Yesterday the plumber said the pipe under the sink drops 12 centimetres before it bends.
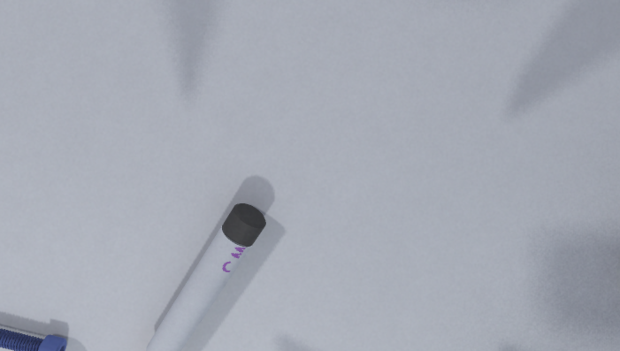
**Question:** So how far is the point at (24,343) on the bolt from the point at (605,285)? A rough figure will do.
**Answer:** 25 centimetres

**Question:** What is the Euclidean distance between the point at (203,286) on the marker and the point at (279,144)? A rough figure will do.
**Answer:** 6 centimetres

